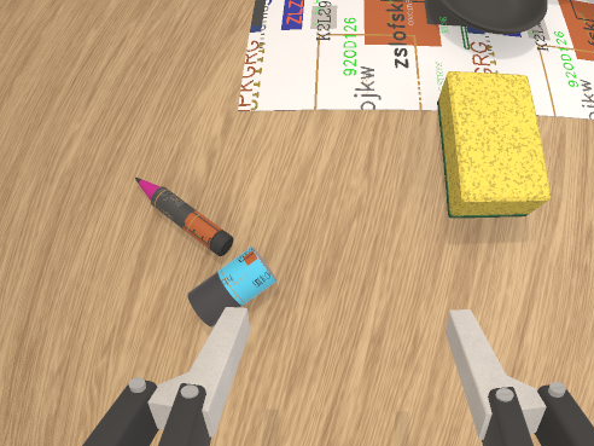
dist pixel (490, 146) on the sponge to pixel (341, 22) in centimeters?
16.3 cm
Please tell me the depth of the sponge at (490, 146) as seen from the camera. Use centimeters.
22.6 cm
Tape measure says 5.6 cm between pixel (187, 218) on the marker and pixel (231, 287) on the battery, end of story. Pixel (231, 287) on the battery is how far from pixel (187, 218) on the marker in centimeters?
5.6 cm
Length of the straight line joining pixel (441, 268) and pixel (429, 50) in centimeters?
16.4 cm
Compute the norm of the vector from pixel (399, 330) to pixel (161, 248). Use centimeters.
16.3 cm
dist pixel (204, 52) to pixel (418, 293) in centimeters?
24.1 cm
